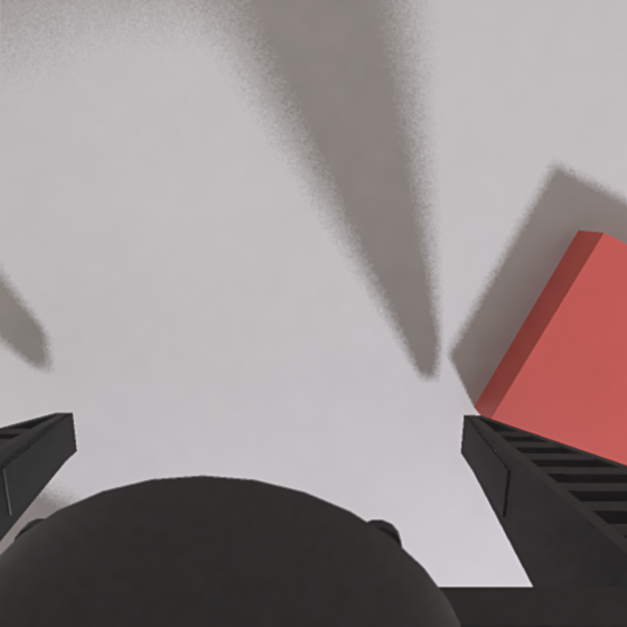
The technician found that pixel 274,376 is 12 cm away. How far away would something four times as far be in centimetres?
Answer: 48 cm
